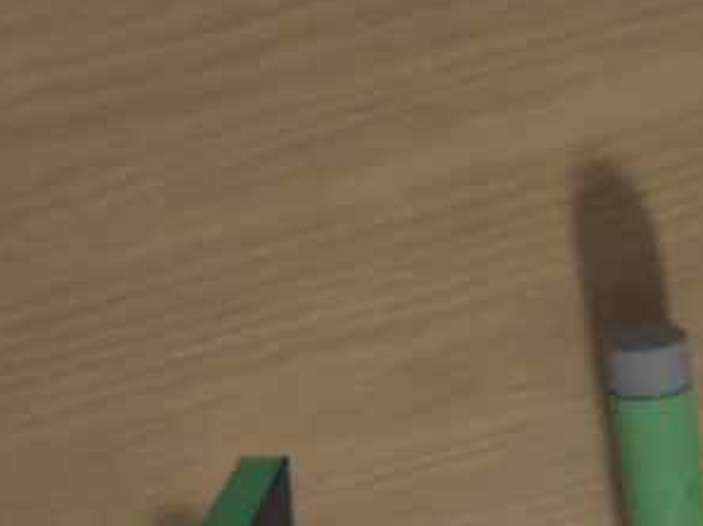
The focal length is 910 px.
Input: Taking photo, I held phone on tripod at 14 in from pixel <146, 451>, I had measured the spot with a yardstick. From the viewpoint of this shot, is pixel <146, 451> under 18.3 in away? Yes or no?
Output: Yes
